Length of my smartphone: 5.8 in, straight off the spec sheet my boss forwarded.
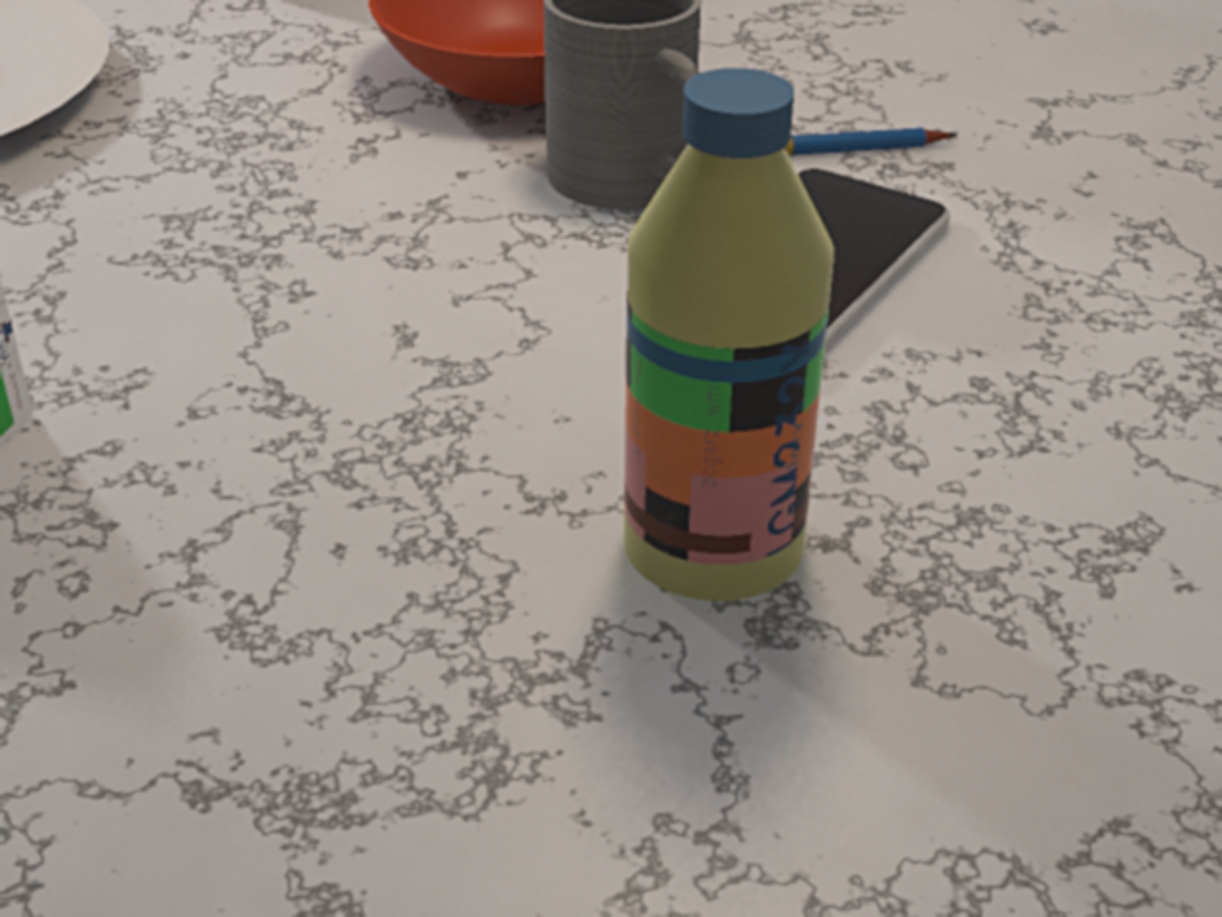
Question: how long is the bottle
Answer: 6.4 in

